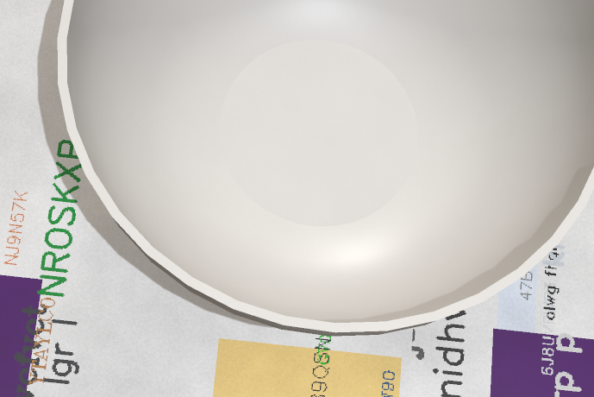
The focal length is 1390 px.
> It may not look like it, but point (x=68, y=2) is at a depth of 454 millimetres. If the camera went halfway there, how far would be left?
That comes to 227 millimetres.
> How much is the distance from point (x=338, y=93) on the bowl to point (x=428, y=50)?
The straight-line distance between point (x=338, y=93) on the bowl and point (x=428, y=50) is 38 millimetres.
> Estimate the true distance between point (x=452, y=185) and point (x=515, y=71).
Measured point to point, point (x=452, y=185) and point (x=515, y=71) are 47 millimetres apart.
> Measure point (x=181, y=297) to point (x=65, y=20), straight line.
The vector from point (x=181, y=297) to point (x=65, y=20) has a length of 109 millimetres.
